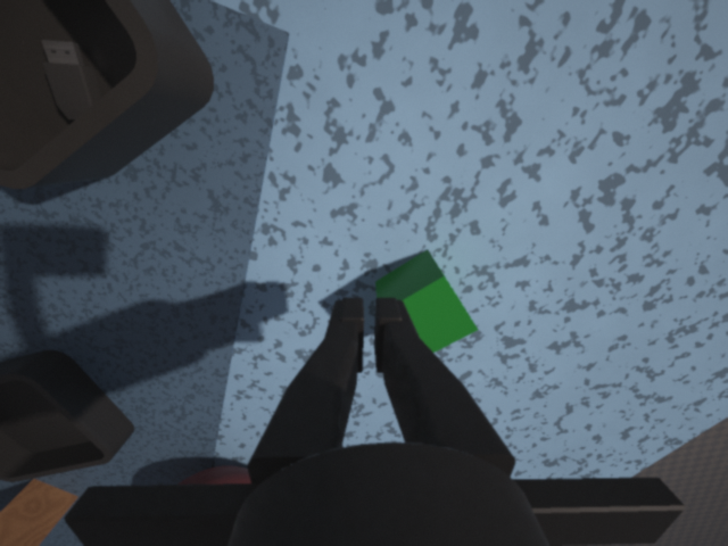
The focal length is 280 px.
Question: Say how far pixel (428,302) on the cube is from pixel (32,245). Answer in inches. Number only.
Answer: 10

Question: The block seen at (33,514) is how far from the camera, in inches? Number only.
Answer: 10.6

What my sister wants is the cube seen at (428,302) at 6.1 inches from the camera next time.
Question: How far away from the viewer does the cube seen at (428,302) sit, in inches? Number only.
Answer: 5.9

